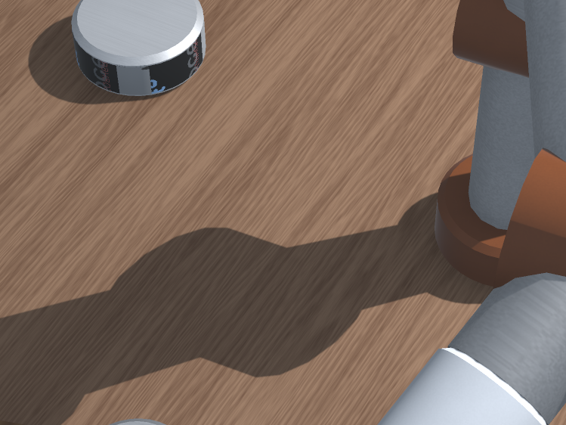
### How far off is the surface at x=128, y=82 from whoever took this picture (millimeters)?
approximately 1013 millimeters

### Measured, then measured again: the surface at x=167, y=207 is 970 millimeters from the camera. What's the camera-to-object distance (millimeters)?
970 millimeters

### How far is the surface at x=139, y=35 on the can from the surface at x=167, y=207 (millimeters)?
approximately 122 millimeters

